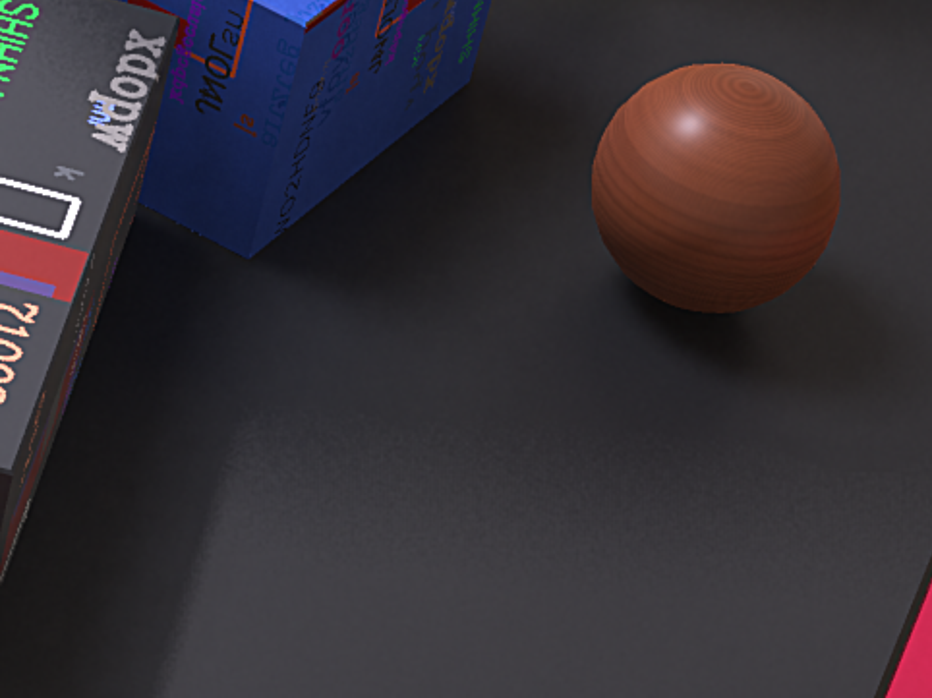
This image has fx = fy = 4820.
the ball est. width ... 0.07 m
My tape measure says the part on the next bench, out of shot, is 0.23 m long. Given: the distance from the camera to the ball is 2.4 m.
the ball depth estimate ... 2.4 m
